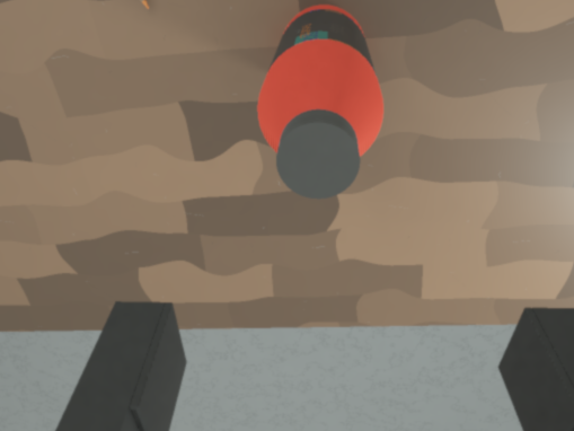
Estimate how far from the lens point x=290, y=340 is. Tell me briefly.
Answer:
It's 139 centimetres away.
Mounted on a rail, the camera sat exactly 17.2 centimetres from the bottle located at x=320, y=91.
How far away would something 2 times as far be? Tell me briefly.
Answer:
That would be 34.4 centimetres.
